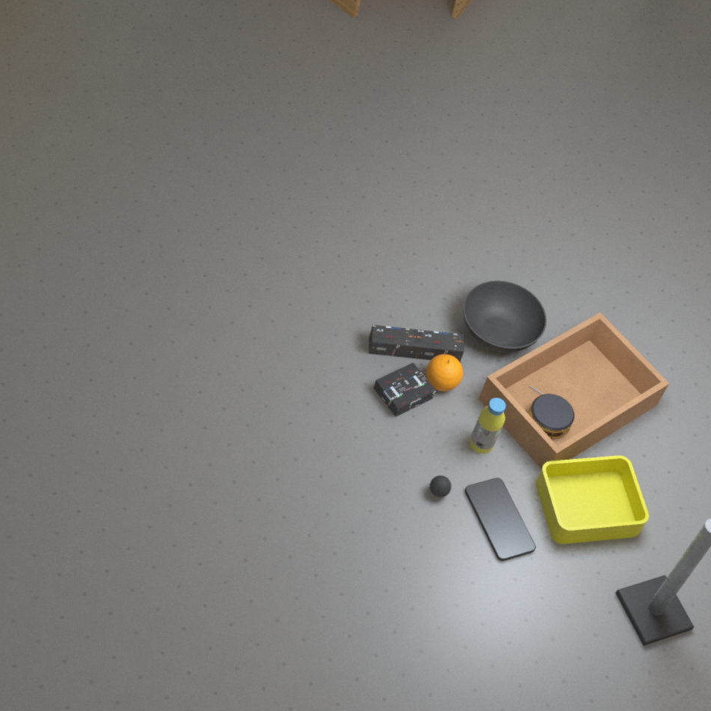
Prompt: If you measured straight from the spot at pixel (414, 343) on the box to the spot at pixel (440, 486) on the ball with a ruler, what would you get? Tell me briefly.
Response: Roughly 0.32 m in a straight line.

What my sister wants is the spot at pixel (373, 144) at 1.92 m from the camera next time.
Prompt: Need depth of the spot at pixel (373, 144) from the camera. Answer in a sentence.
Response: It's roughly 3.21 m from the lens.

